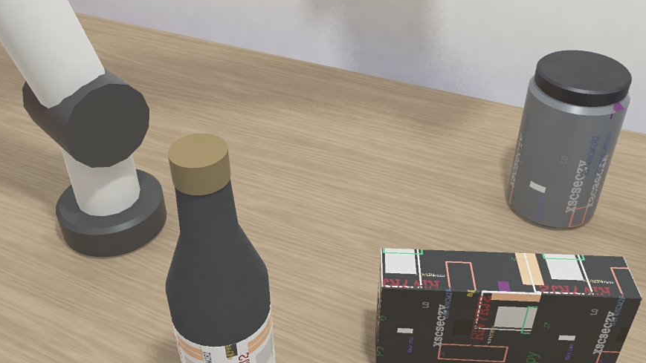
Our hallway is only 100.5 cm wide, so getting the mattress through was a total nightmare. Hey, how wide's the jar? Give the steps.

Distance from the camera ≈ 56.9 cm
Opposite edges: (520, 123), (612, 152)
Apparent size = √((612 − 520)² + (152 − 123)²) = 96 px
Focal length ≈ 650 px
True size = distance from the camera × apparent size ÷ focal length = 56.9 × 96 ÷ 650 = 8.4 cm
